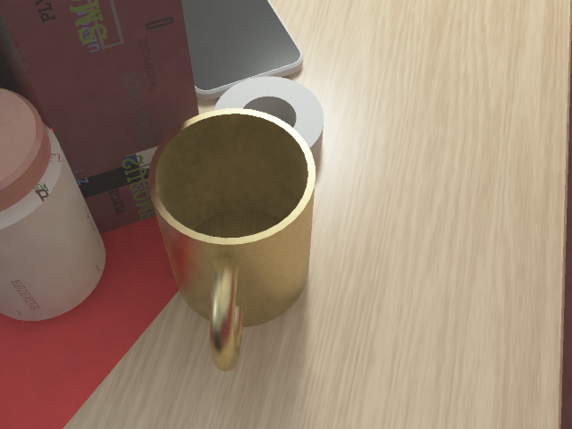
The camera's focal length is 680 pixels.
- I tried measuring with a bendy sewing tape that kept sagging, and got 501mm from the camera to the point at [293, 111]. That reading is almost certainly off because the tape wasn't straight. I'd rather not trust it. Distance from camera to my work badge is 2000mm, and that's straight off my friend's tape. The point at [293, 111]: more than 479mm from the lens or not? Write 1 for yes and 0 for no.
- 0
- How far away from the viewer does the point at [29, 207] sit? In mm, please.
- 268mm
